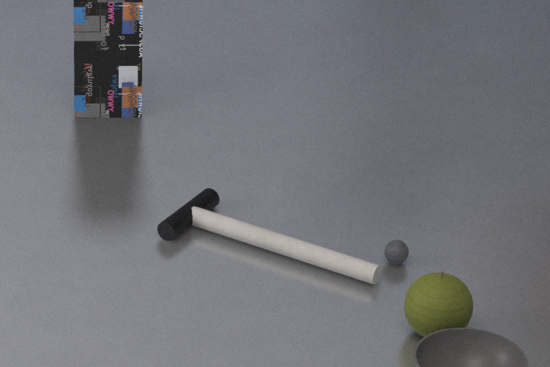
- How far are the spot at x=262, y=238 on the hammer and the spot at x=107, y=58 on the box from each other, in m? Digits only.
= 0.43
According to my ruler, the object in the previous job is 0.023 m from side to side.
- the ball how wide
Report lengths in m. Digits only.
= 0.03
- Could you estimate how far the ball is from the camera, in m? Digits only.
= 2.31
